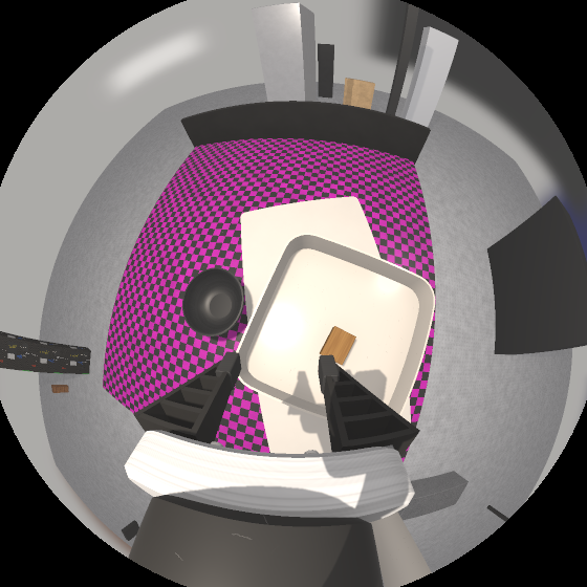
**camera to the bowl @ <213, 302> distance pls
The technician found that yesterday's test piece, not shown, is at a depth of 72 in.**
It's about 15.4 in away.

